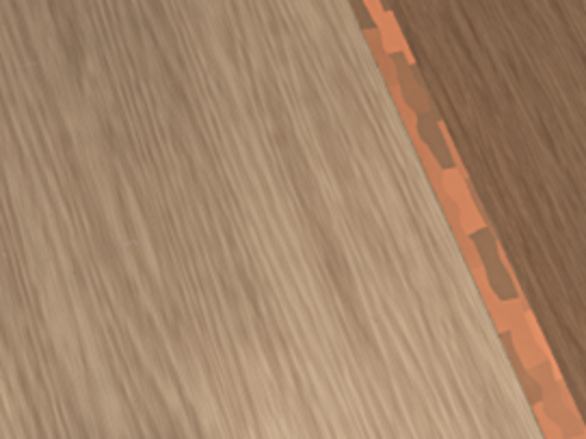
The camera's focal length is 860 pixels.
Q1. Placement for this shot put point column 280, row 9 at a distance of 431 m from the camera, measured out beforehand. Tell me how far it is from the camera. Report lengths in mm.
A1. Roughly 431 mm. The 431 m figure must have the wrong number or unit.

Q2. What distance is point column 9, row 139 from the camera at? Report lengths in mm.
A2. 390 mm

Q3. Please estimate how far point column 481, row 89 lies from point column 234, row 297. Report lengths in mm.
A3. 832 mm

